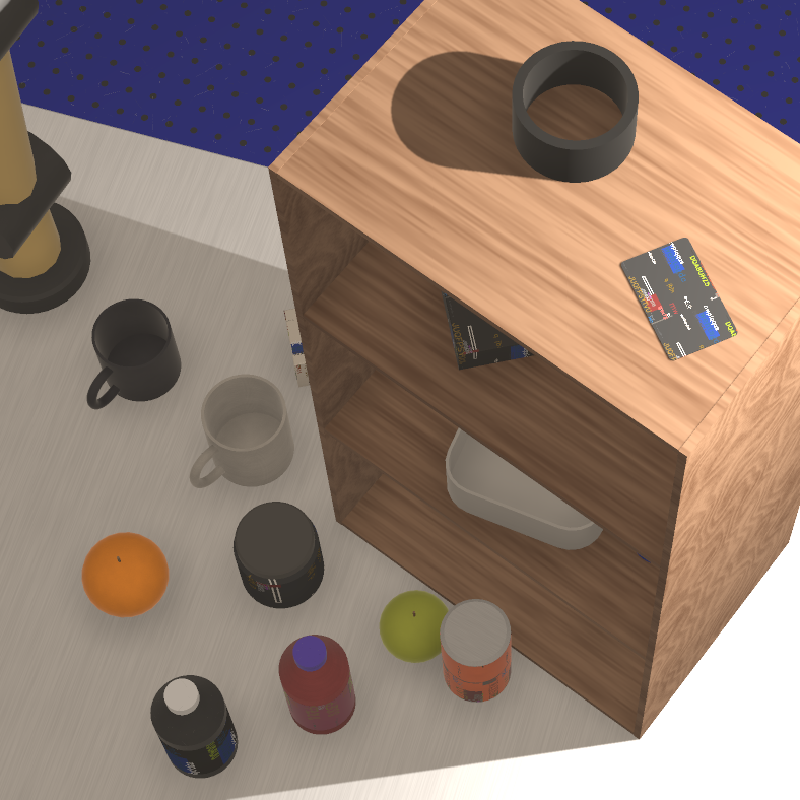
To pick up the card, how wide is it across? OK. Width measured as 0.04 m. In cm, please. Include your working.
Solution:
Physical span = 4.0 cm, as given
So the width is 4.0 cm.
